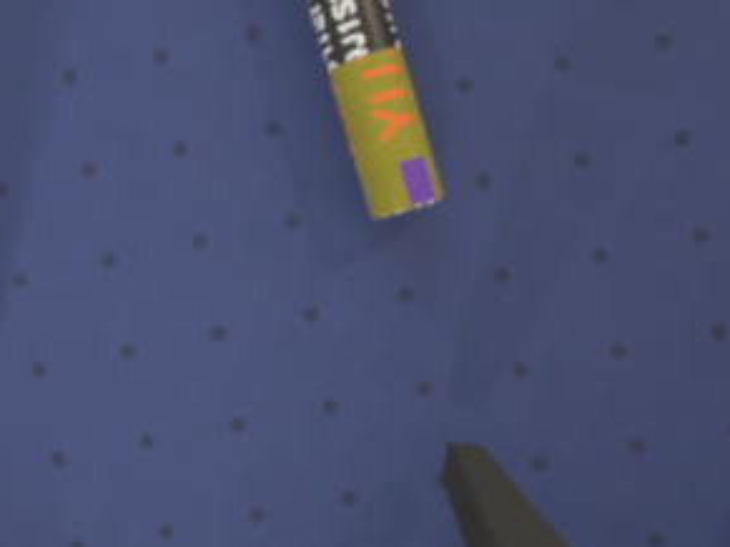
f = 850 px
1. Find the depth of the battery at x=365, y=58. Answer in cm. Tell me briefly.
12.1 centimeters, roughly.
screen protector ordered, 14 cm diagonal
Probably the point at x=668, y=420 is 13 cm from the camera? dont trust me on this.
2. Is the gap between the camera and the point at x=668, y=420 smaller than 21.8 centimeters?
Yes.
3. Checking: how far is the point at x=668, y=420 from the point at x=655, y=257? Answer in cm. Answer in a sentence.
They're about 2.4 centimeters apart.
